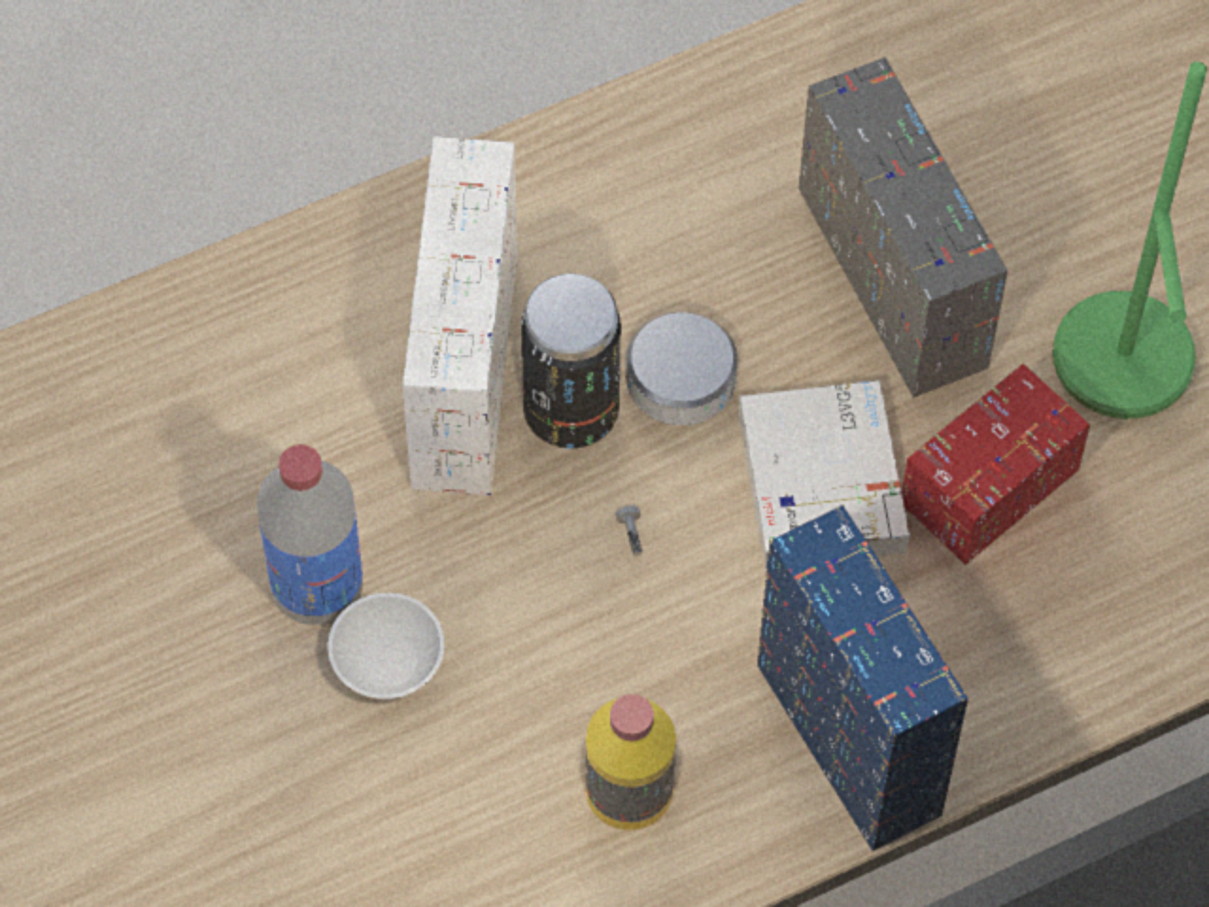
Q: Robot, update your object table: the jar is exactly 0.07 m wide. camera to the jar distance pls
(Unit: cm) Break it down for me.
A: Real span: about 7.0 cm (as stated)
Opposite edges: (522, 360), (618, 360)
Span in the image = 618 - 522 = 96 px
Focal length: about 3750 px
Depth = focal length * real span / span in the image = 3750 * 7.0 / 96 = 273.4 cm
